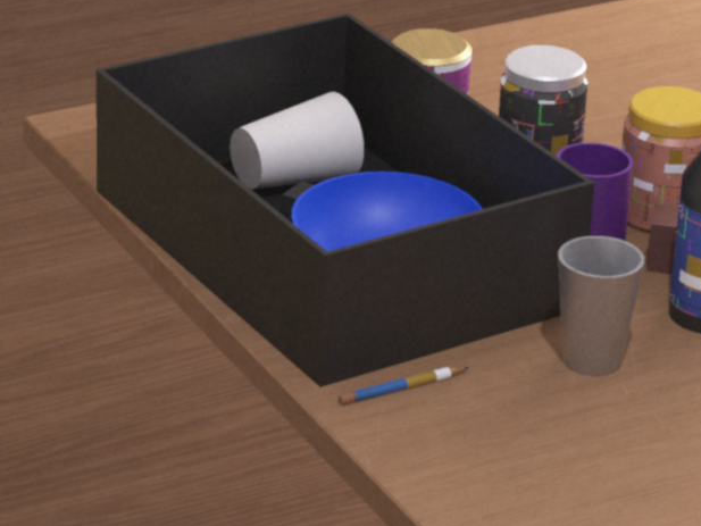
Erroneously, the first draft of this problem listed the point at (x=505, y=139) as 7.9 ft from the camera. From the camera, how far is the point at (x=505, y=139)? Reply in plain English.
8.2 ft, roughly.
